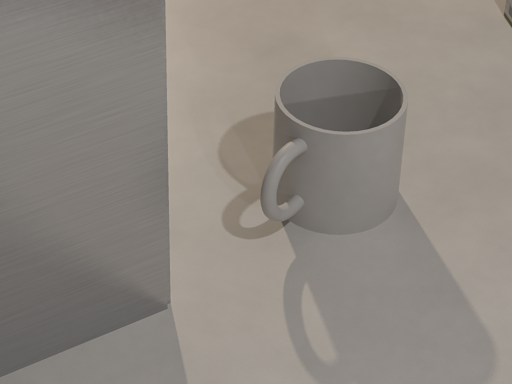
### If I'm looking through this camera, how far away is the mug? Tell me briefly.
938 millimeters.

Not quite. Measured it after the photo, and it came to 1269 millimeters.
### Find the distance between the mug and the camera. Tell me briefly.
Depth: 1269 millimeters.

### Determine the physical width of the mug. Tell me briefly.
110 millimeters wide.

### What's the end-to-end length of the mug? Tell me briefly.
155 millimeters.

